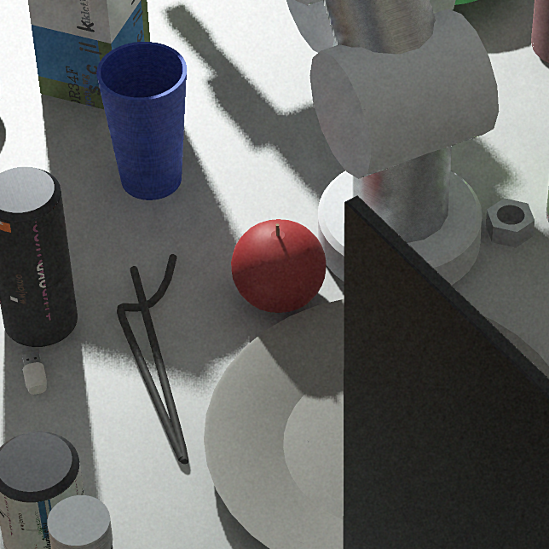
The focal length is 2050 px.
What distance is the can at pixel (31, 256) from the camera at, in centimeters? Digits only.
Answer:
139.5
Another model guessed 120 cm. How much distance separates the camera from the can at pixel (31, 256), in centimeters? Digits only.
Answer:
139.5
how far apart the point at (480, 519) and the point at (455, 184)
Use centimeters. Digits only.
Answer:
53.3
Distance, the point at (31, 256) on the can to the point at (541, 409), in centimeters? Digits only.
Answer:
56
